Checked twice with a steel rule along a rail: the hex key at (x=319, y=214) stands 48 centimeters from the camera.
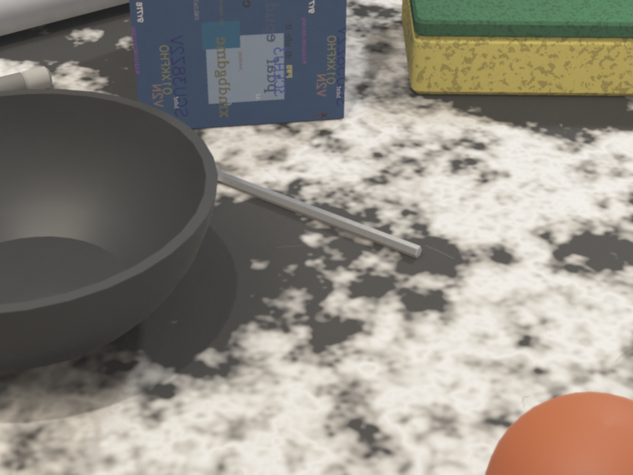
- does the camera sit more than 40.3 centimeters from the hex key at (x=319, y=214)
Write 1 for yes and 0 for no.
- 1
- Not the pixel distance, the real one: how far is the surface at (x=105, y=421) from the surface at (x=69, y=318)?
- Around 4.6 centimeters.
